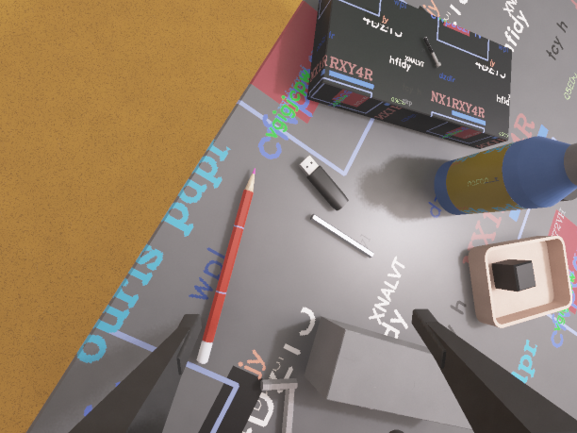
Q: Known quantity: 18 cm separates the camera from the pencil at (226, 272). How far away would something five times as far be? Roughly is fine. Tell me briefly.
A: That would be 90 cm.
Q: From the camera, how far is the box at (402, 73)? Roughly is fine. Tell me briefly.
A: The depth at the box at (402, 73) is 21 cm.
